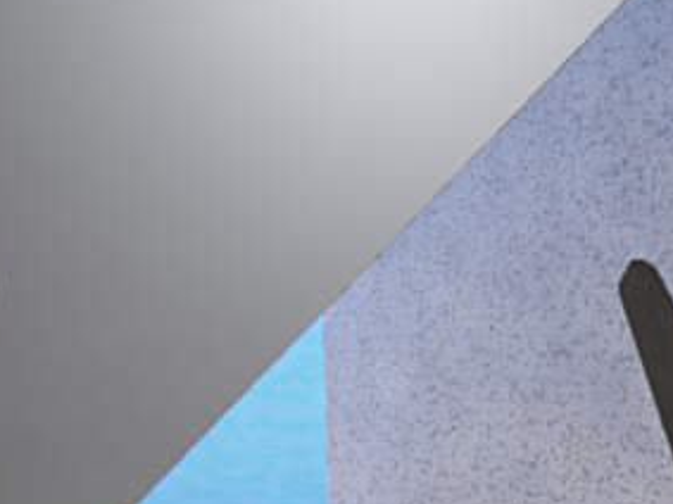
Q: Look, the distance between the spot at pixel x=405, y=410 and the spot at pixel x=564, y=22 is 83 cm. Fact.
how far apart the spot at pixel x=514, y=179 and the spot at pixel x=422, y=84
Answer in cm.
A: 72.2
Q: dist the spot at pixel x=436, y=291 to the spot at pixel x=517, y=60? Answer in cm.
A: 79.9
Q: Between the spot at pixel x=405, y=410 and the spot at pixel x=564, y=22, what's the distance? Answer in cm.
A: 83
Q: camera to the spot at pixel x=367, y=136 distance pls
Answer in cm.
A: 33.6
